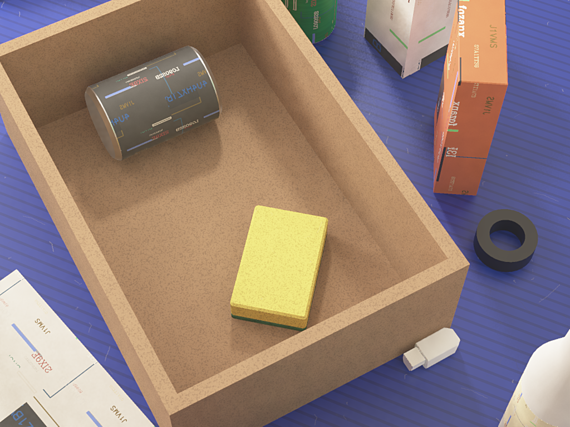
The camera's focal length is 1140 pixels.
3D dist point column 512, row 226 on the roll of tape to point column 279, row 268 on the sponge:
21.9 centimeters
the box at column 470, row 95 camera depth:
93.4 centimeters
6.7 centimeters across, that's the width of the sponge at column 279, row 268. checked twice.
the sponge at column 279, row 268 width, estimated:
6.7 centimeters
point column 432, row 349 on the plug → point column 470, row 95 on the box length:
21.4 centimeters
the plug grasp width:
2.2 centimeters
